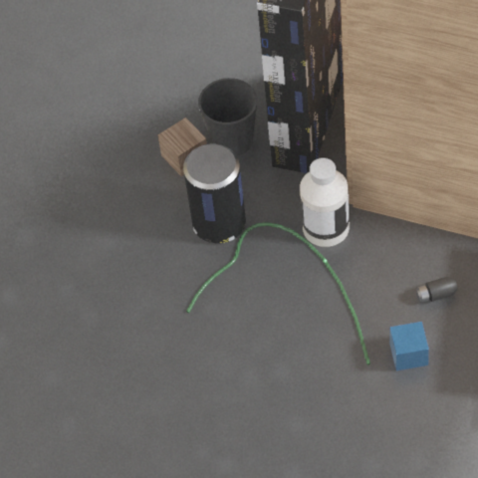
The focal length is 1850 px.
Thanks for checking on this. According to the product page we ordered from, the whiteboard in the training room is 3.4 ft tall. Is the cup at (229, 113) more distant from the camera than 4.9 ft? yes
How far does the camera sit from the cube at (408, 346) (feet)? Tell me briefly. It's about 7 ft away.
